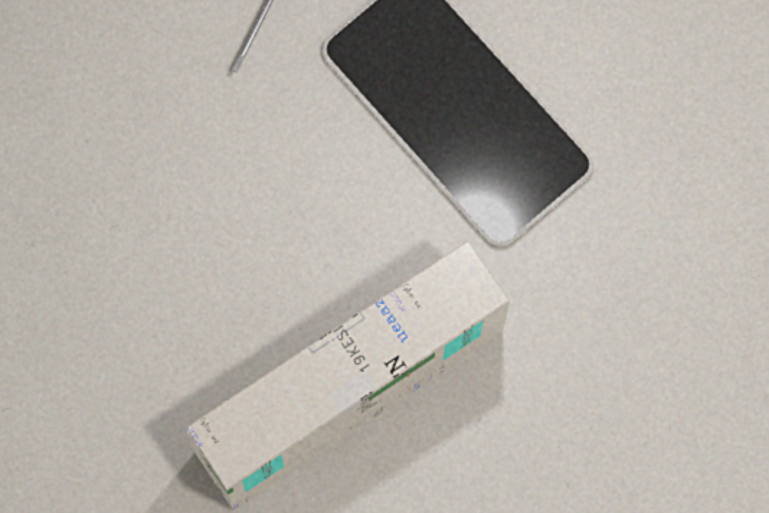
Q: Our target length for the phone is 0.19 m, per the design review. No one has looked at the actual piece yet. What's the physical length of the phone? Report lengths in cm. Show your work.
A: Depth ≈ 174.8 cm
Endpoints: (366, 6), (549, 210)
Apparent size = √((549 − 366)² + (210 − 6)²) = 274 px
Focal length ≈ 3190 px
Real size = depth × apparent size / focal length = 174.8 × 274 / 3190 = 15.0 cm
